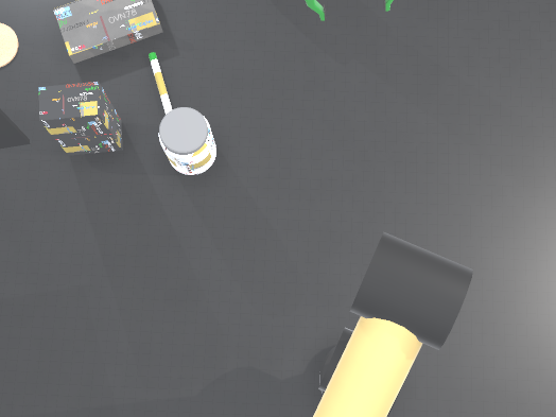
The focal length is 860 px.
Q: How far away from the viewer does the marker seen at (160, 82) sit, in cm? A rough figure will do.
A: 156
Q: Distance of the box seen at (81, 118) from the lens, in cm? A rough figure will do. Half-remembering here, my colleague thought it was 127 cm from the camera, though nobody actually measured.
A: 137
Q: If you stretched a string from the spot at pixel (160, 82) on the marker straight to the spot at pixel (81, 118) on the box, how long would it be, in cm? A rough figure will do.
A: 22
